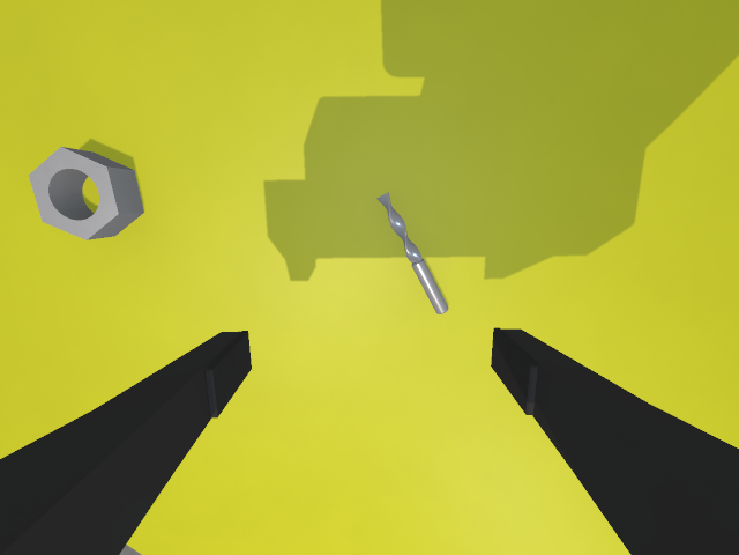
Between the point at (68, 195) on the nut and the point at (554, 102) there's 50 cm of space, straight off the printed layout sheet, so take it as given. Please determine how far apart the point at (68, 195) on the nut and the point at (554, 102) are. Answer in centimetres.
50 cm
